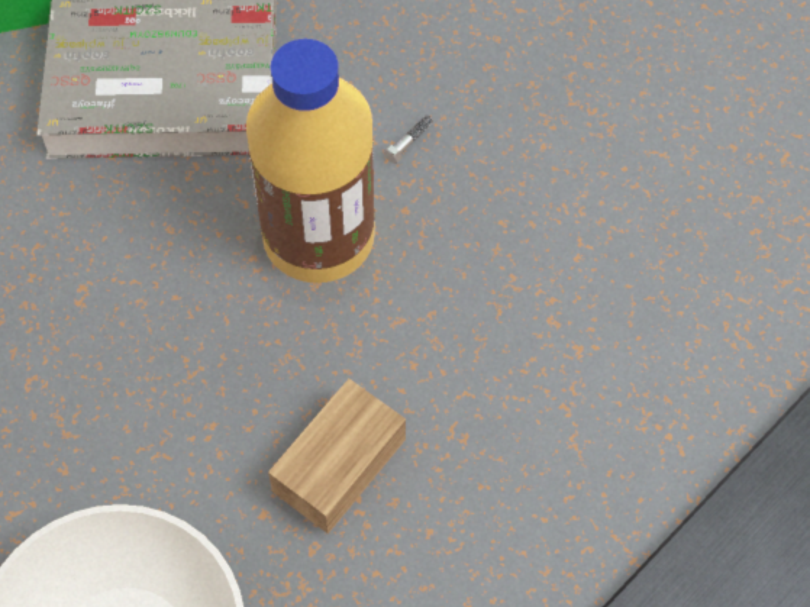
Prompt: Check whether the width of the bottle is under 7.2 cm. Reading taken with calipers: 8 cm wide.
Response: nope

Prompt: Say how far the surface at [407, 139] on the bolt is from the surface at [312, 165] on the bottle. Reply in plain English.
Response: 19.2 cm

